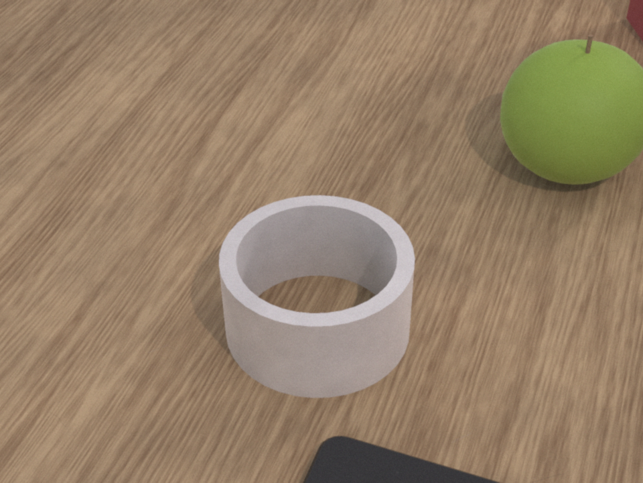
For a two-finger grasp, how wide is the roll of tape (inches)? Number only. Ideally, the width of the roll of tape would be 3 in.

3.4

